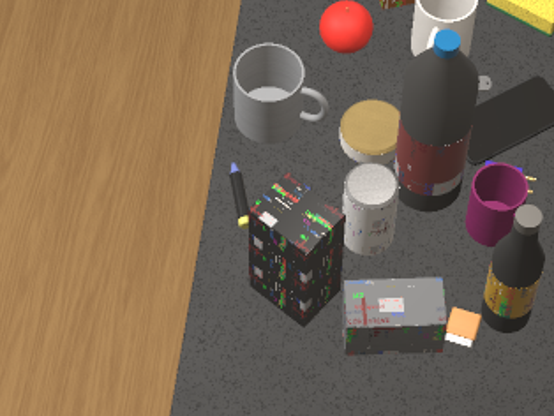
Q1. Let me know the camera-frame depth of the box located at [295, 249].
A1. Approximately 6.7 feet.

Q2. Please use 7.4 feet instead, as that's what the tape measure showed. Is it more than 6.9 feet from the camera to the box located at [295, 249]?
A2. Yes

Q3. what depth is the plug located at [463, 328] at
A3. Depth: 7.9 feet.

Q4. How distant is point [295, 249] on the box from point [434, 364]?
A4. It comes to 0.9 feet.

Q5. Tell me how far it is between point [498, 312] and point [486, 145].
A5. I get 1 foot.

